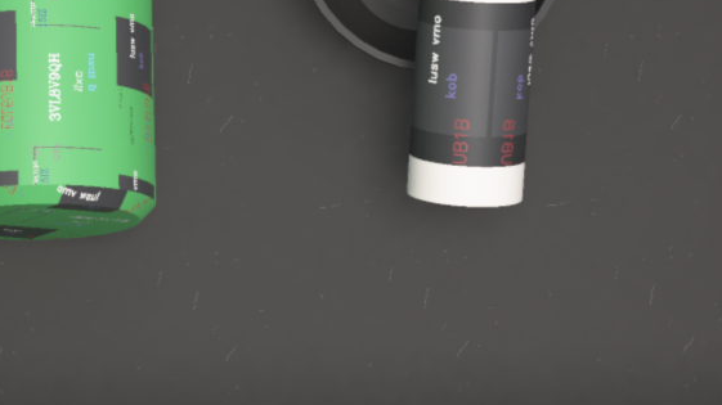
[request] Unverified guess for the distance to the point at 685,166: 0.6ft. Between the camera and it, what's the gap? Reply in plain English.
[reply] The distance from the camera to the point at 685,166 is 4.6ft.
